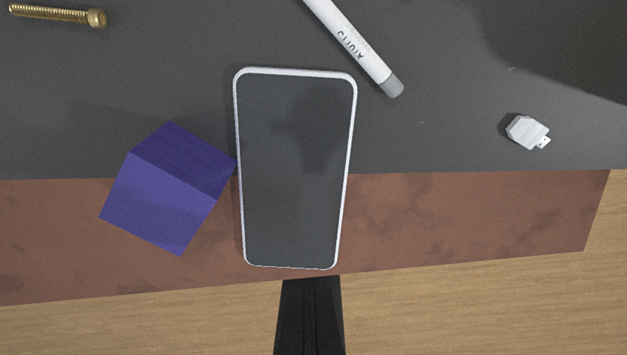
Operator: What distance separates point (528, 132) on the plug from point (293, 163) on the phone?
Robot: ~13.9 centimetres
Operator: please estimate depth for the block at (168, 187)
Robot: ~15.8 centimetres
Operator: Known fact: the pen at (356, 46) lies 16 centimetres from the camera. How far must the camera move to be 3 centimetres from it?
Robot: 13 centimetres
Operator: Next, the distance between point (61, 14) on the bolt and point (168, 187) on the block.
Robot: ~10.1 centimetres
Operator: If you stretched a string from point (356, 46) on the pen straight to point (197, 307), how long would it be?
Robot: ~164.1 centimetres
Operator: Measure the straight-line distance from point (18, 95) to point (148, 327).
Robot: ~176.5 centimetres
